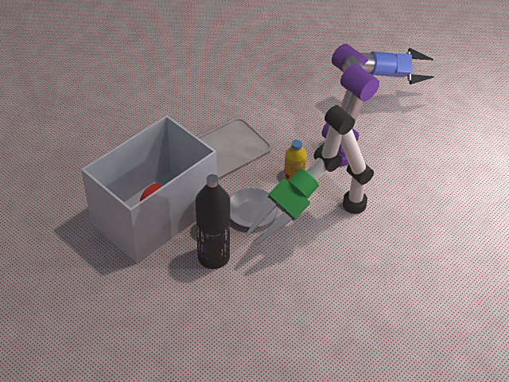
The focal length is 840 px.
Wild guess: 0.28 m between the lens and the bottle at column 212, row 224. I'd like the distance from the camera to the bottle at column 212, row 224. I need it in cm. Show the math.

True span ≈ 8.3 cm
Opposite edges: (196, 221), (229, 221)
Span in pixels = 229 - 196 = 33 px
Distance = focal length × true span / span in pixels = 840 × 8.3 / 33 = 211.3 cm
